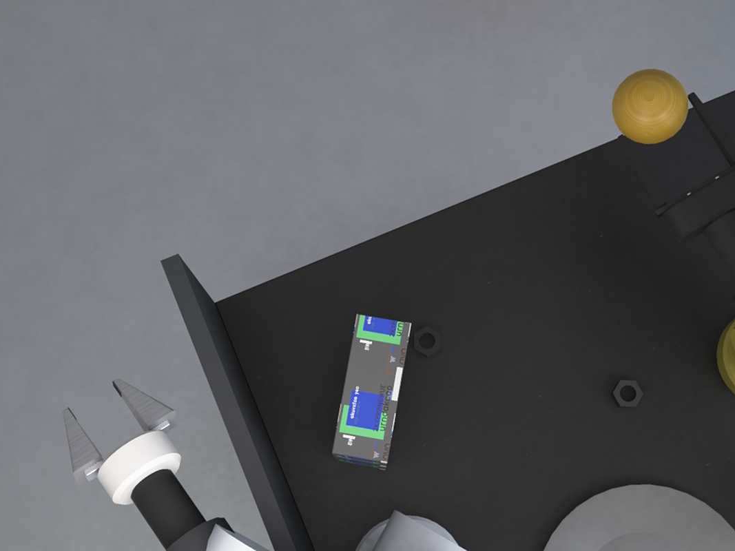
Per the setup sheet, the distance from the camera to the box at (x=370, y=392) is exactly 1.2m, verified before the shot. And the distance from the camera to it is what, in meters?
1.2
